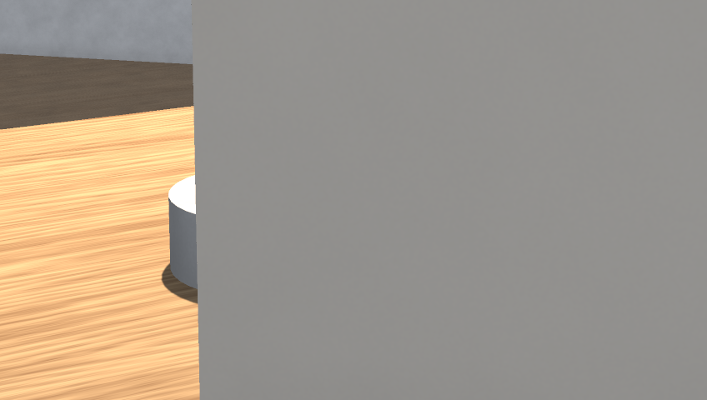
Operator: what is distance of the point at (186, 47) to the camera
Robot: 4019mm
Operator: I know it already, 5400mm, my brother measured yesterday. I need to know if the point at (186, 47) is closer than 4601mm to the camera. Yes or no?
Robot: no
